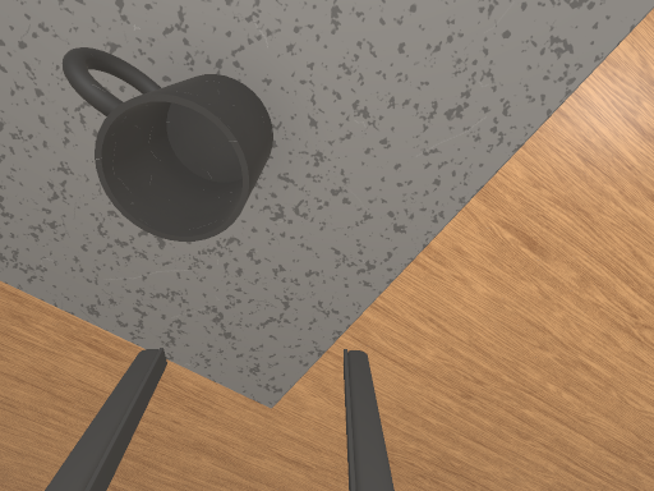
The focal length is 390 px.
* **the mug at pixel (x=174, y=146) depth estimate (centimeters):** 25.5
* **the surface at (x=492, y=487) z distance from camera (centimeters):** 162.3
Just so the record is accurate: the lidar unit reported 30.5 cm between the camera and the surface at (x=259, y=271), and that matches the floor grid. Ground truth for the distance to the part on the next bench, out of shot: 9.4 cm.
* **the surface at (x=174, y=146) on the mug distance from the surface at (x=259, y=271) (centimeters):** 10.9
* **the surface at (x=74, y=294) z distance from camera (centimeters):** 31.8
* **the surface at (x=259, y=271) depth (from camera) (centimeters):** 30.5
